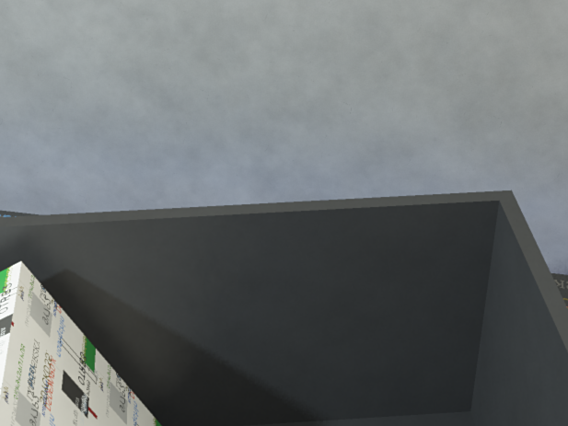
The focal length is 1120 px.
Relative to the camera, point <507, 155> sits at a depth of 1193 millimeters.
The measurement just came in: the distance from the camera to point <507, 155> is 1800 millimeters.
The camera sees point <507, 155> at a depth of 1800 millimeters.
